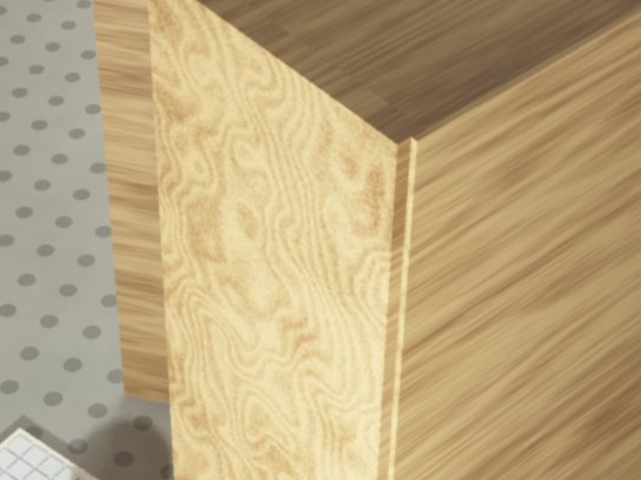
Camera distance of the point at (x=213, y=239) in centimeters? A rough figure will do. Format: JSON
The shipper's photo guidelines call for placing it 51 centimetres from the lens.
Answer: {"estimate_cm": 95}
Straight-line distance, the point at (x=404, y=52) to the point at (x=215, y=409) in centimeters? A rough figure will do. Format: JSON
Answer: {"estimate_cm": 31}
